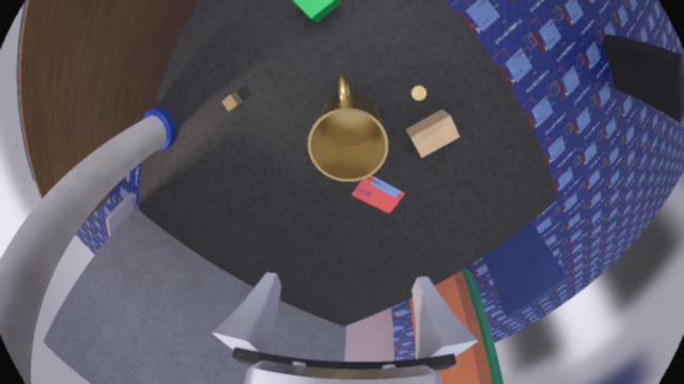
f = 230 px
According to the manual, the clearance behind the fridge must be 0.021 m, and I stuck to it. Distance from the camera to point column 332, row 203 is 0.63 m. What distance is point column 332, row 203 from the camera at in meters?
It's 0.63 m, as stated.
